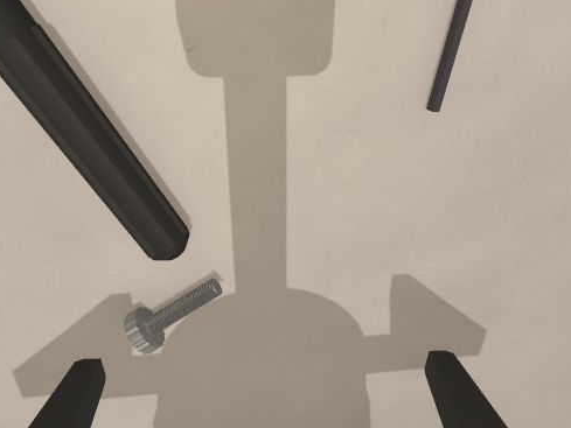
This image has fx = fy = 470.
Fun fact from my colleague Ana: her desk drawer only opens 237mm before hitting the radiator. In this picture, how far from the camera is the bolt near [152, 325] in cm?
14.6
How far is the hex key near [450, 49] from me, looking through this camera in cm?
12.2
